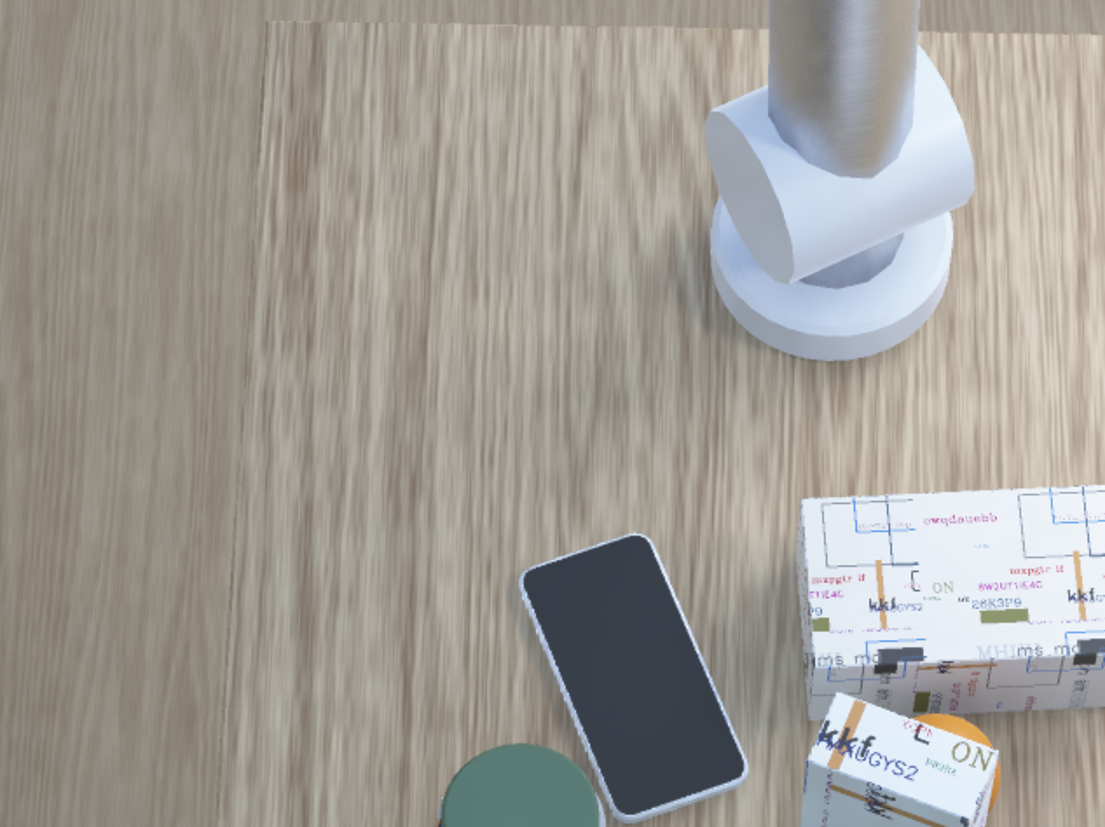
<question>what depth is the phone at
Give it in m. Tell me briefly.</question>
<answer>The phone sits about 2.44 meters away.</answer>
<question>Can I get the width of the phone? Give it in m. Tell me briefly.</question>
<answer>I'd put it at 0.08 meters.</answer>
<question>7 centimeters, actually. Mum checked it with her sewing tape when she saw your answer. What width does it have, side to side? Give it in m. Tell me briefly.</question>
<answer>According to the information above, 0.07 meters.</answer>
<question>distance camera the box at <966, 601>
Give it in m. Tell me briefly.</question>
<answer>The camera is 2.2 meters from the box at <966, 601>.</answer>
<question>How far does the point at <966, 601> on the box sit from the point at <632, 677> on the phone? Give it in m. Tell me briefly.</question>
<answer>Straight line: 0.17 meters.</answer>
